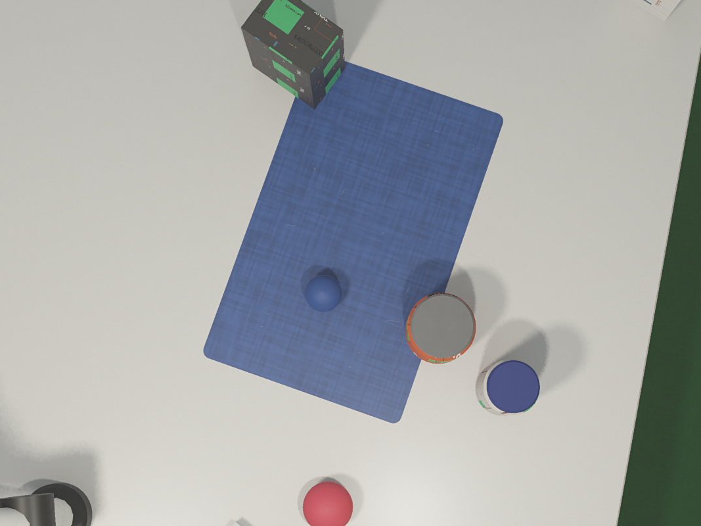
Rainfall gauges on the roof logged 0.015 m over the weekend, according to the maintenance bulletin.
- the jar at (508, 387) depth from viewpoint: 1.4 m
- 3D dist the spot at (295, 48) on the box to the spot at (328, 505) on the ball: 0.5 m
